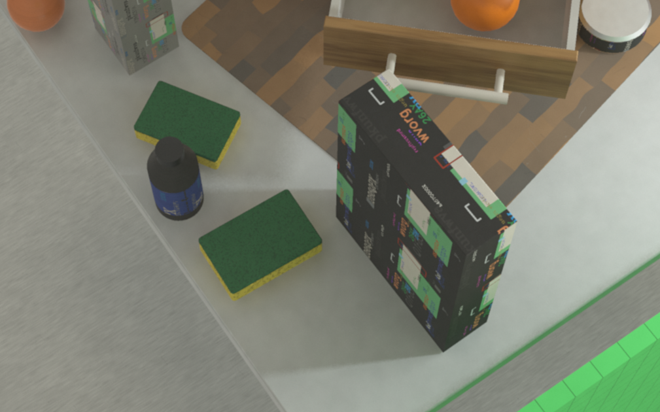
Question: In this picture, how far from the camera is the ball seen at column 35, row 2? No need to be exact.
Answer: 1.7 m.

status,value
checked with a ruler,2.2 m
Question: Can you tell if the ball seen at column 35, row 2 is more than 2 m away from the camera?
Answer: Yes.

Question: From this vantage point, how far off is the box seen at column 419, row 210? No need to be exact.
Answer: 1.8 m.

